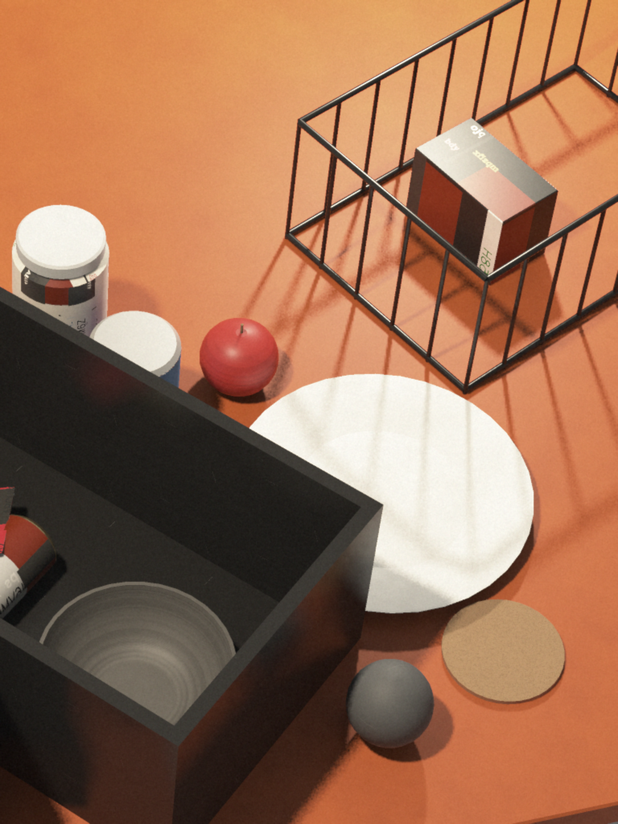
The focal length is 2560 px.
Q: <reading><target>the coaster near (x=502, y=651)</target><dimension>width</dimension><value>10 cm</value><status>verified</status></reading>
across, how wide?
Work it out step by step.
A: Real size = 10.0 cm (as stated)
So the width is 10.0 cm.
